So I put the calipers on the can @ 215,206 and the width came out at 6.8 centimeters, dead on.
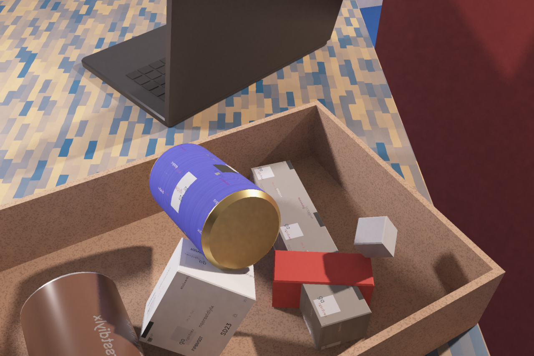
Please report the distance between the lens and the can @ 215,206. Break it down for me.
True size = 6.8 cm (your figure)
Endpoints: (184, 233), (242, 175)
Apparent size = √((242 - 184)² + (233 - 175)²) = 82 px
Focal length ≈ 510 px
Distance = focal length × true size / apparent size = 510 × 6.8 / 82 = 42.3 cm
